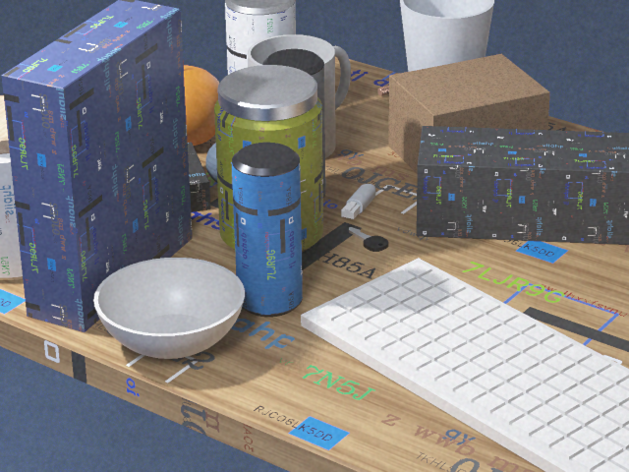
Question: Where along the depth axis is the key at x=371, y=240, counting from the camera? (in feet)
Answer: About 5.2 ft

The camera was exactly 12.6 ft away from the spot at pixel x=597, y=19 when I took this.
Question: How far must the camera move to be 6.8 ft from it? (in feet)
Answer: 5.8 ft

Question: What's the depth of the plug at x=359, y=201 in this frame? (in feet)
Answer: About 5.4 ft

